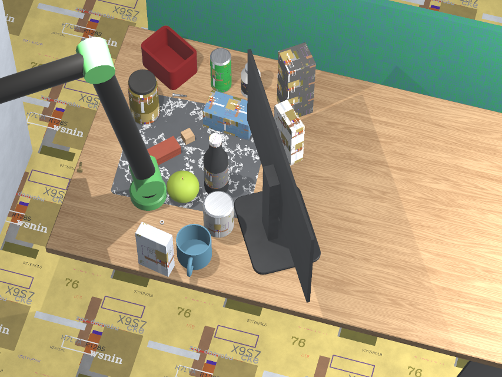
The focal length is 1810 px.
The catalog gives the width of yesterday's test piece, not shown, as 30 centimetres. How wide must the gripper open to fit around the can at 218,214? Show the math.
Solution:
Depth ≈ 434.3 cm
Edges: (203, 214), (233, 213)
Span in pixels = √((233 − 203)² + (214 − 213)²) = 30 px
True span = depth × span in pixels ÷ focal length = 434.3 × 30 ÷ 1810 = 7.2 cm
